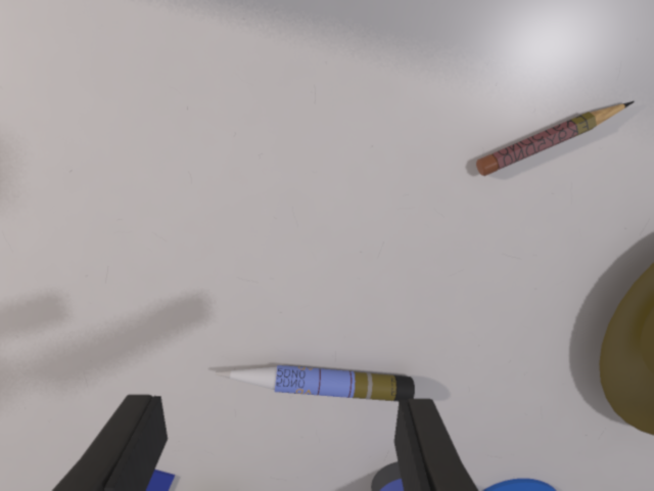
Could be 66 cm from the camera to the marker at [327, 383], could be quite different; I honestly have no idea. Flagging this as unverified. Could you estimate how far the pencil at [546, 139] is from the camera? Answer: Roughly 22.4 cm.
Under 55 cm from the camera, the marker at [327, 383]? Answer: yes
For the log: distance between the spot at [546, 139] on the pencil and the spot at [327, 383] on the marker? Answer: Roughly 19.6 cm in a straight line.
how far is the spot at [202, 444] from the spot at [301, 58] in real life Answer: I get 26.9 cm.
